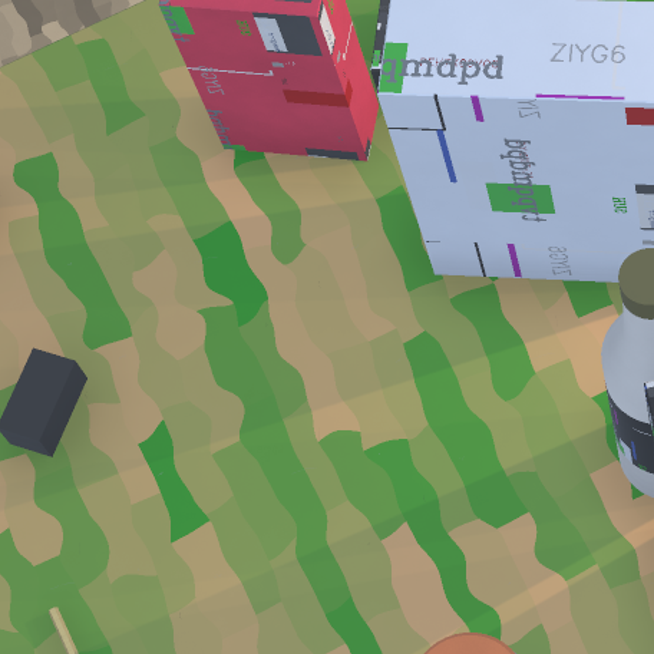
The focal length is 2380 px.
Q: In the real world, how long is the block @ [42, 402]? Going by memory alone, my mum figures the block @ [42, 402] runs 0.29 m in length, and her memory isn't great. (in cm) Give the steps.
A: Depth ≈ 138.5 cm
Opposite edges: (22, 447), (62, 357)
Apparent span = √((62 - 22)² + (447 - 357)²) = 98 px
True span = depth · apparent span / focal length = 138.5 · 98 / 2380 = 5.7 cm
